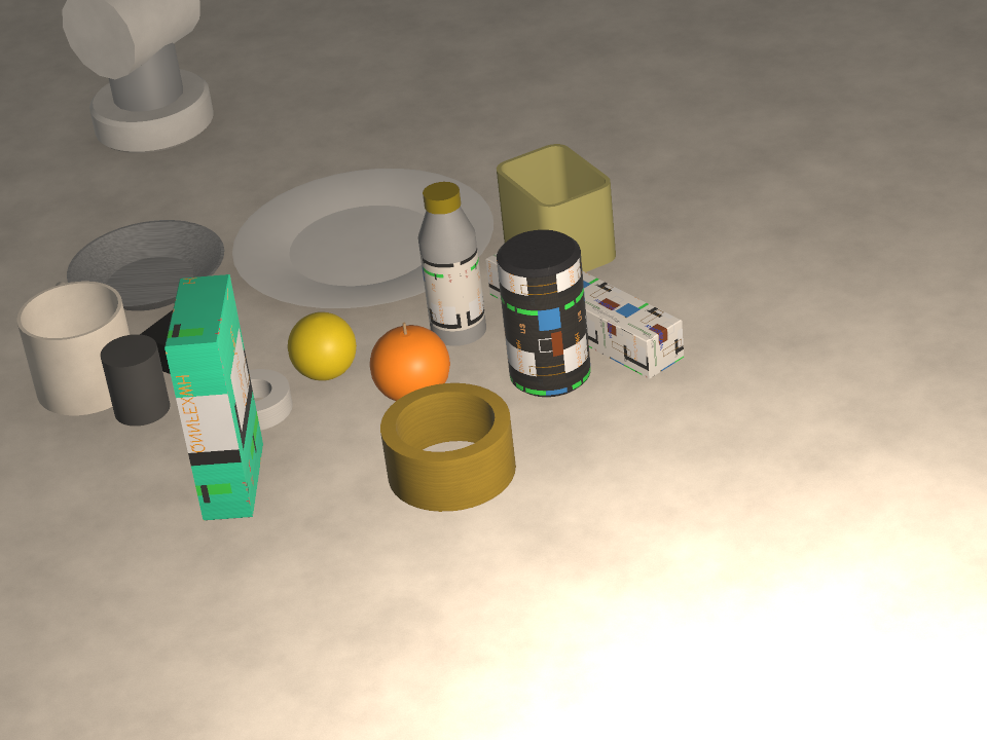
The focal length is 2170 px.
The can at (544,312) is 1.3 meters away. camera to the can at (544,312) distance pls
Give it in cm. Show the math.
Distance from the camera ~ 130.0 cm, as given
So the depth is 130.0 cm.
